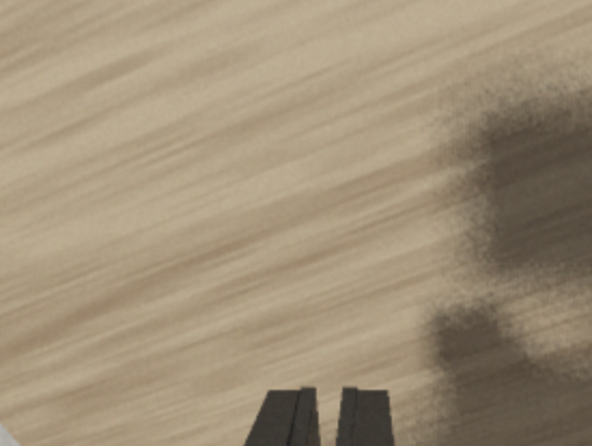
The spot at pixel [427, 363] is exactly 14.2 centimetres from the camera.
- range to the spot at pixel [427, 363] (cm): 14.2
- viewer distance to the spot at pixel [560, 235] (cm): 12.7
